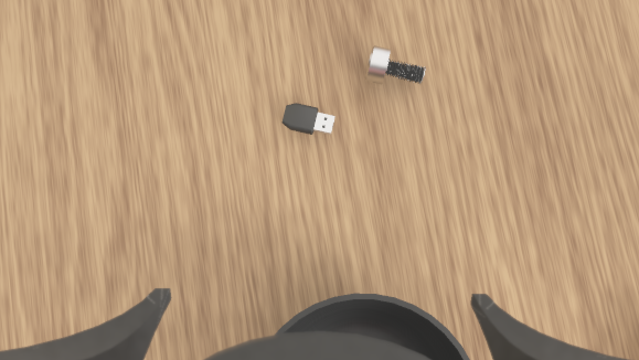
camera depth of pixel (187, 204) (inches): 11
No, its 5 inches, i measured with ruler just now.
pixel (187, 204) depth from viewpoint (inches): 5
